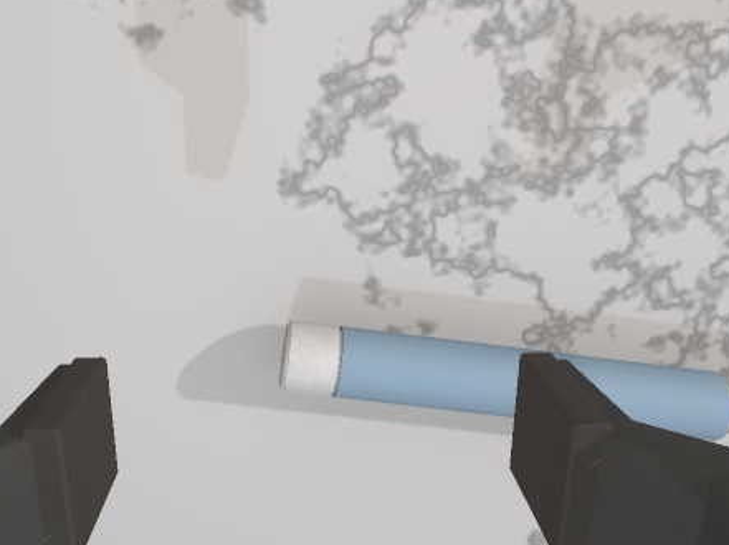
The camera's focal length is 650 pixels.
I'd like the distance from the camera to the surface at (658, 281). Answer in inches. 7.5
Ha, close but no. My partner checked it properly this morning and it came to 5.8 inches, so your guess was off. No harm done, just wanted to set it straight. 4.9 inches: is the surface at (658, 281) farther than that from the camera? Yes.
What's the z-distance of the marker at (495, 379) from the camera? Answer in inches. 5.3
